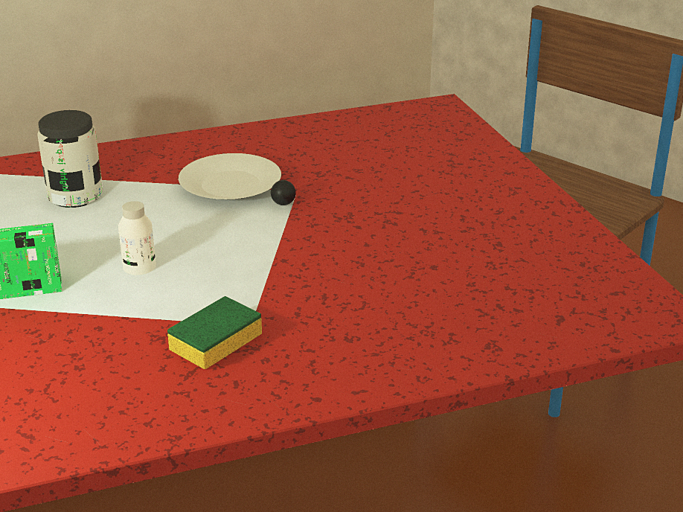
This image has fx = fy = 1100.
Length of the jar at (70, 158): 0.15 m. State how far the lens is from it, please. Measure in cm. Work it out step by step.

Actual span ≈ 15.0 cm (your figure)
Edges: (63, 110), (77, 206)
Span in the image = √((77 − 63)² + (206 − 110)²) = 97 px
Distance from the camera = focal length × actual span / span in the image = 1100 × 15.0 / 97 = 170.1 cm
